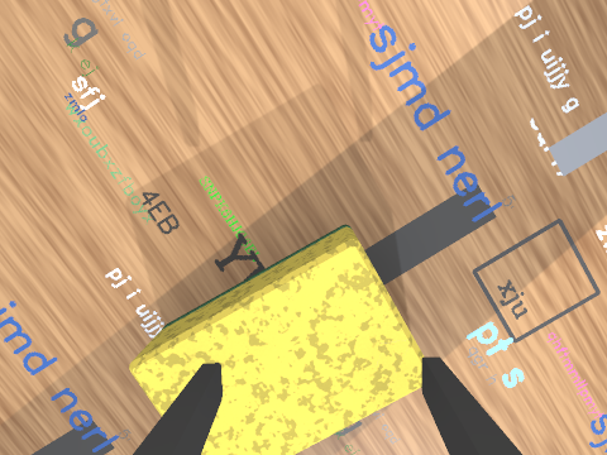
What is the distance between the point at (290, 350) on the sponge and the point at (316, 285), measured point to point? roughly 2.5 cm
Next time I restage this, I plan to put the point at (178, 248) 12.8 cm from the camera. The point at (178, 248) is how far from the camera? roughly 17.9 cm
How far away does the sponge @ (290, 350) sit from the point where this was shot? roughly 14.6 cm
